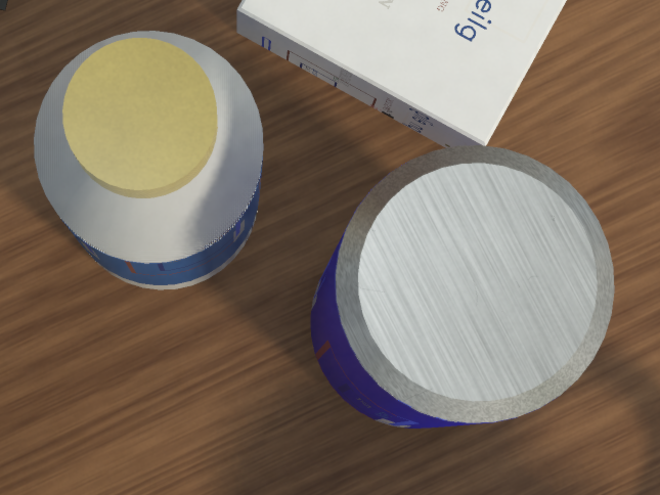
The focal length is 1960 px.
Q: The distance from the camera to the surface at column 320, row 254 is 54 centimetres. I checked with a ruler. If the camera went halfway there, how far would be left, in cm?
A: 27 centimetres
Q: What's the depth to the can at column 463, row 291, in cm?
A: 39.6 centimetres
